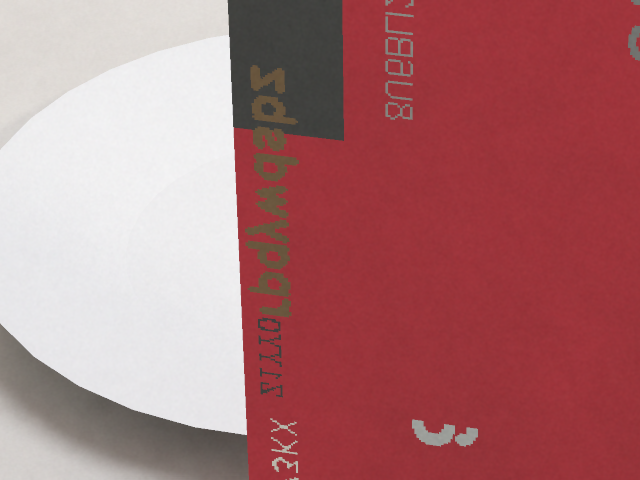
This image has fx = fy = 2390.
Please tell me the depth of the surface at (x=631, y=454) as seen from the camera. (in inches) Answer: 15.3 inches.
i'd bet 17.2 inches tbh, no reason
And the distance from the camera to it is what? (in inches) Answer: 15.3 inches.
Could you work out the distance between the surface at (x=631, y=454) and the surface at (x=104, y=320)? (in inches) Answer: 9.8 inches.
